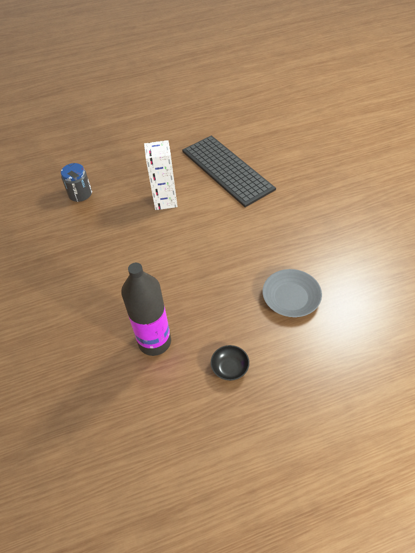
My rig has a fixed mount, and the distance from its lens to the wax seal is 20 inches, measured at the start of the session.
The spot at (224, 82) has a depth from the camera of 77.9 inches.
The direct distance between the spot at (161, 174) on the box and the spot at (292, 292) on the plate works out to 20.7 inches.
